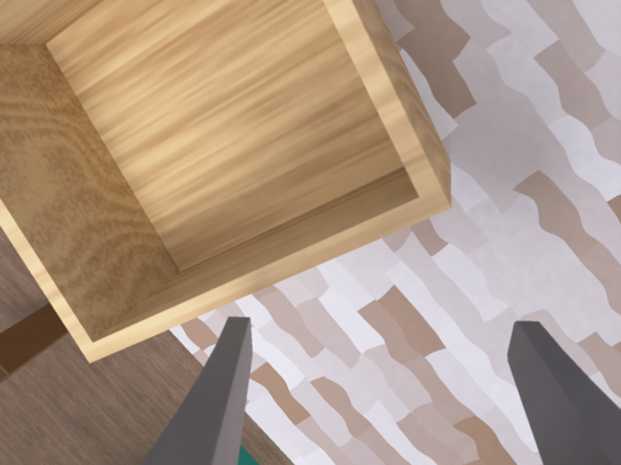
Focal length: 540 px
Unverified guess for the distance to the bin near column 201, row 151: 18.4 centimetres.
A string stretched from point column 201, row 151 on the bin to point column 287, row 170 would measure 3.5 centimetres.
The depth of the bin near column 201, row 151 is 21 centimetres.
